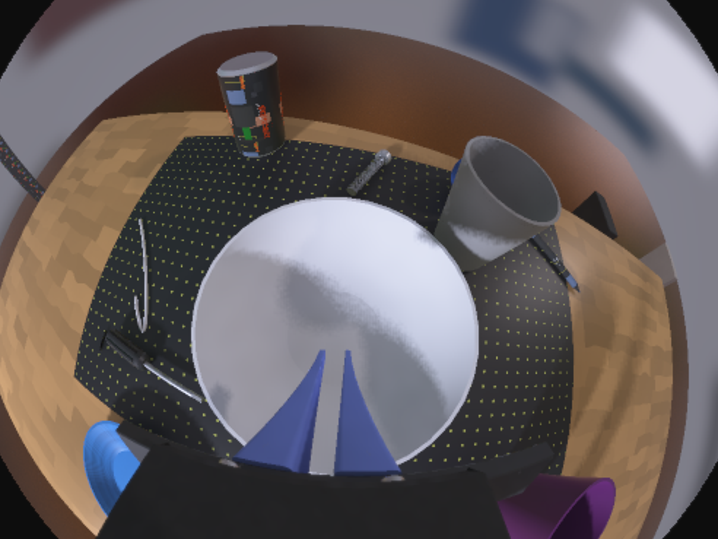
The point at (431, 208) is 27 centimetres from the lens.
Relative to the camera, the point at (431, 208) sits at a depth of 27 centimetres.
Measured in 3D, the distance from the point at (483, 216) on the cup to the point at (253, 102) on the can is 24.2 centimetres.
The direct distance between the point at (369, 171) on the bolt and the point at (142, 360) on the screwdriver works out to 29.9 centimetres.
